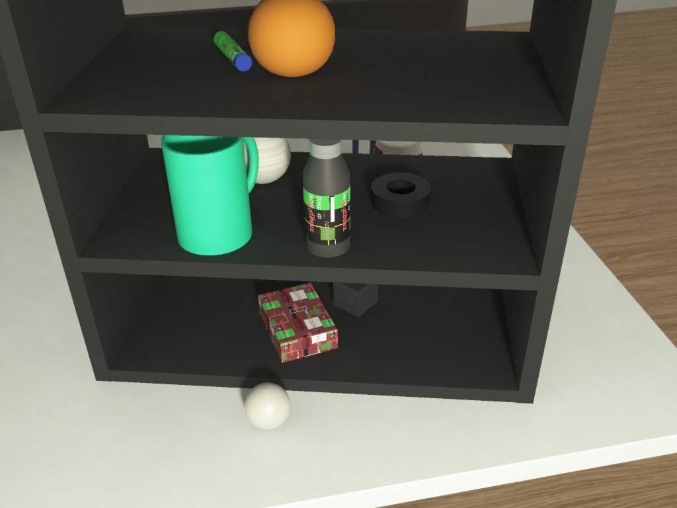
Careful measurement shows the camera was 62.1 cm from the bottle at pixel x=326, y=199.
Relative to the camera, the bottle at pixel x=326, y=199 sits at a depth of 62.1 cm.
